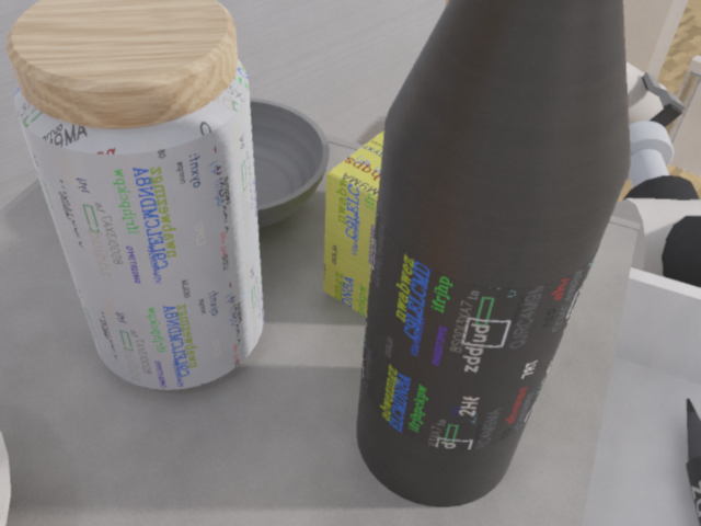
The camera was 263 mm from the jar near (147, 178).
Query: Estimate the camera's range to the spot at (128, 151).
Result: The depth is 254 mm.
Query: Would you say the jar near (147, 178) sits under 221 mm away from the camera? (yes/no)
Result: no
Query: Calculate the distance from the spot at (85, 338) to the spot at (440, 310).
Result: I get 231 mm.
